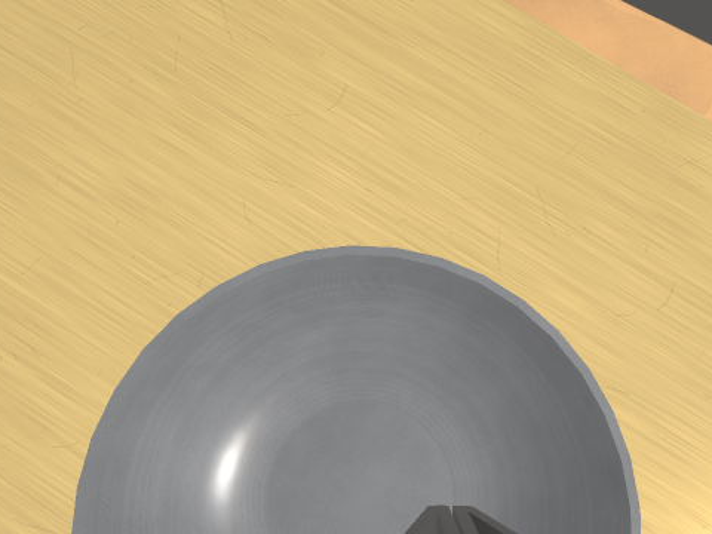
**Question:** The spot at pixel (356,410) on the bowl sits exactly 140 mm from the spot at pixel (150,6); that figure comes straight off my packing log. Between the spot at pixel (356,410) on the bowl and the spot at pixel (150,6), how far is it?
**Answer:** 140 mm

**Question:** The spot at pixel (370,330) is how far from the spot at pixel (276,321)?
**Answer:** about 25 mm

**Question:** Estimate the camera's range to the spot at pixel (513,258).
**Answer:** about 200 mm

